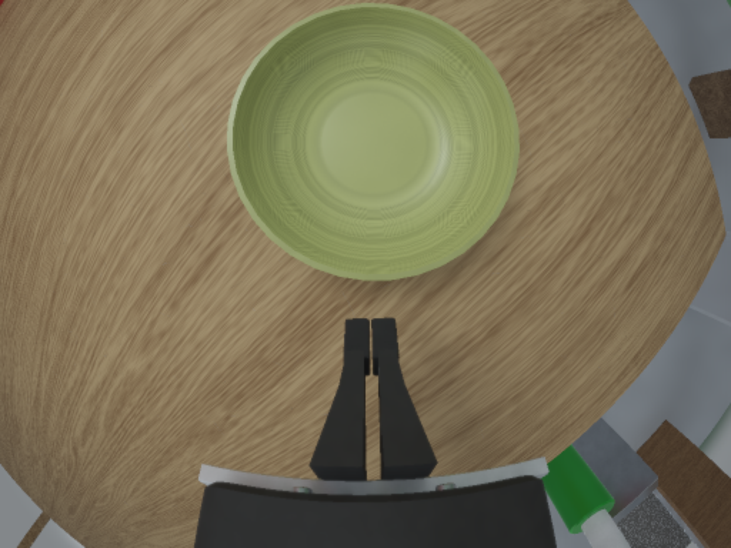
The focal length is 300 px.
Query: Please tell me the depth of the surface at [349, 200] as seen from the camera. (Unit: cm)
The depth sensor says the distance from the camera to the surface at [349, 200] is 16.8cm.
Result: 16.8
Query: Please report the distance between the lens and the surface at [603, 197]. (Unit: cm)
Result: 17.5
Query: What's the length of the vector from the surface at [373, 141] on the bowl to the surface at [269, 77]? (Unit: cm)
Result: 6.9
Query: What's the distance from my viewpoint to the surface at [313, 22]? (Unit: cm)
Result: 11.3
